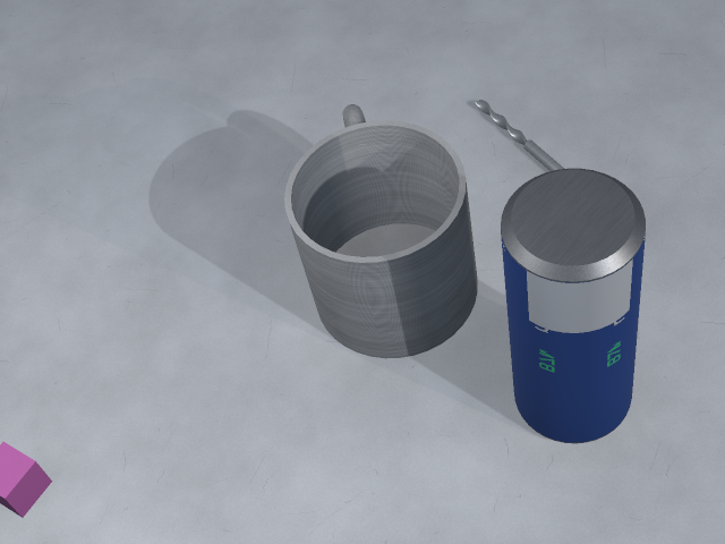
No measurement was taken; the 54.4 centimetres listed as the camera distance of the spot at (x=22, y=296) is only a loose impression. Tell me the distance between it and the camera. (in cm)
That's 61.8 centimetres.
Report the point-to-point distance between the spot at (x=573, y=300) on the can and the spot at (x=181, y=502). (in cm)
That's roughly 21.5 centimetres.
